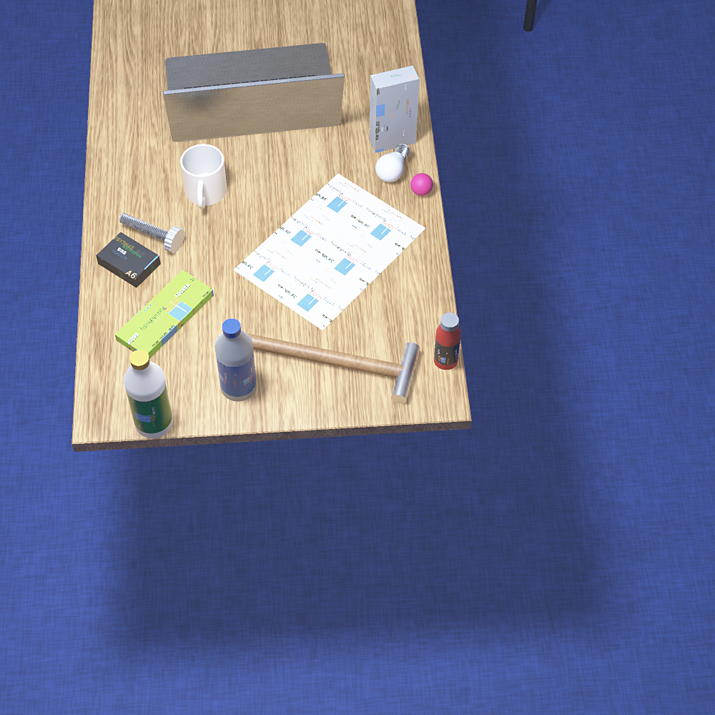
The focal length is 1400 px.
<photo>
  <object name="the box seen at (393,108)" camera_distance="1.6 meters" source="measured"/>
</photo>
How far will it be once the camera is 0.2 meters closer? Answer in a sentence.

That comes to 1.4 meters.

